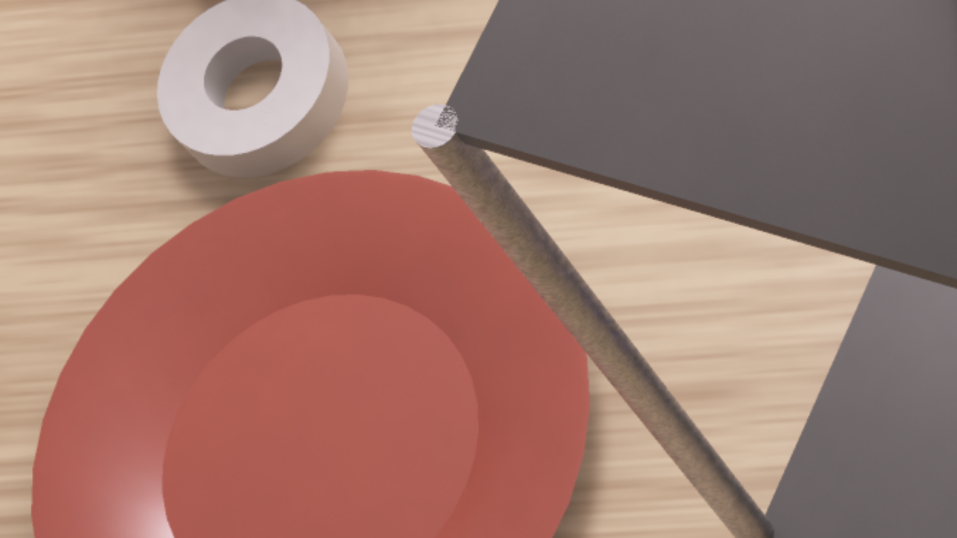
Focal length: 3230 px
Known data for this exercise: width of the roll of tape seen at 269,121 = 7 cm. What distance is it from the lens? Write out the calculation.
Real size = 7.0 cm (from the question)
Endpoints: (185, 148), (321, 21)
Apparent size = √((321 − 185)² + (148 − 21)²) = 186 px
Distance from the camera = focal length × real size / apparent size = 3230 × 7.0 / 186 = 121.6 cm
